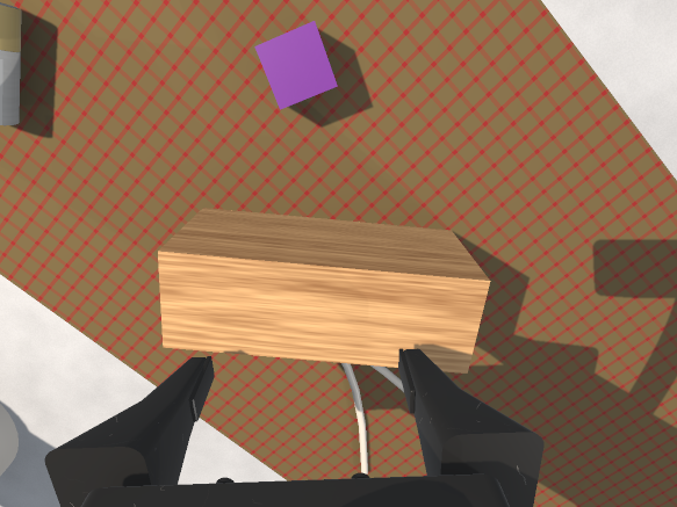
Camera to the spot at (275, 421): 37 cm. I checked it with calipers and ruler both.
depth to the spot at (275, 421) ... 37 cm
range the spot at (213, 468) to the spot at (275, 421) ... 8 cm
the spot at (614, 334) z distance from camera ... 34 cm
